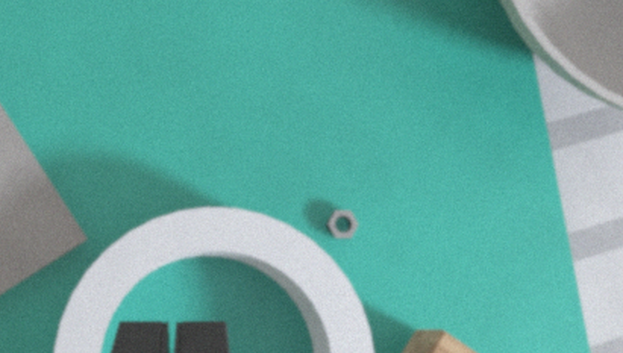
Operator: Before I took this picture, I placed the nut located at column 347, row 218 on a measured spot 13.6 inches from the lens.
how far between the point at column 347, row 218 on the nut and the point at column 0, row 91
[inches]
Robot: 5.2 inches
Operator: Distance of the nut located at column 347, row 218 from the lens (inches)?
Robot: 13.6 inches
